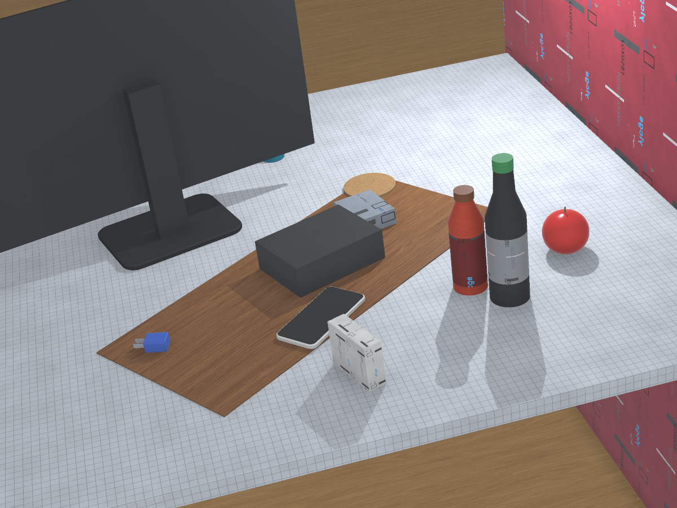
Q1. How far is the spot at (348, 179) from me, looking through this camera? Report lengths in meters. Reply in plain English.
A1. The distance between the lens and the spot at (348, 179) is 2.2 m.

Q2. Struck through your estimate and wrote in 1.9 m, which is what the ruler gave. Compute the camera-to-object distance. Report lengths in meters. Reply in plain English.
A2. The camera sees the spot at (348, 179) at a depth of 1.9 m.

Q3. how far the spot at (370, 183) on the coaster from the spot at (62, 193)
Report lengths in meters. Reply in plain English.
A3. The Euclidean distance from the spot at (370, 183) on the coaster to the spot at (62, 193) measures 0.5 m.

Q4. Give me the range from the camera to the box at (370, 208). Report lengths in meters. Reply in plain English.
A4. The distance from the camera to the box at (370, 208) is 1.8 m.

